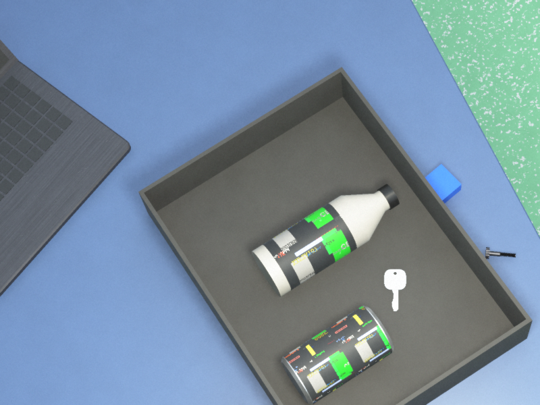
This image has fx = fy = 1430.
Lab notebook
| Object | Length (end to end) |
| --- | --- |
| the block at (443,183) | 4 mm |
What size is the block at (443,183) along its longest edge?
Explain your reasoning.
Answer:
4 mm can't be right, so I'll go by the picture.
Distance from the camera ≈ 179.1 cm
Edge pixels: (433, 170), (454, 195)
Apparent span = sqrt((454 - 433)^2 + (195 - 170)^2) = 33 px
True span = distance from the camera * apparent span / focal length = 179.1 * 33 / 1430 = 4.1 cm
